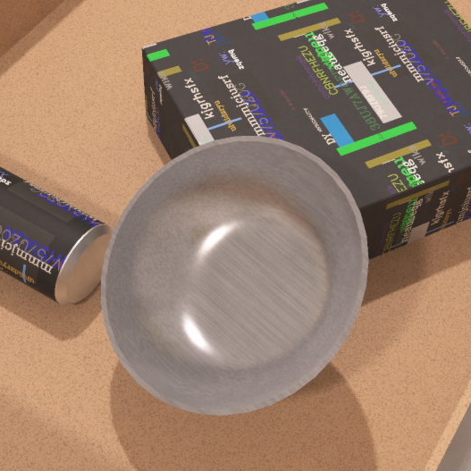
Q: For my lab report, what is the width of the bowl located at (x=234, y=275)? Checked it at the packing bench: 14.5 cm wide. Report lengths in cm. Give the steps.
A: Physical size ≈ 14.5 cm, as given
Answer: 14.5 cm
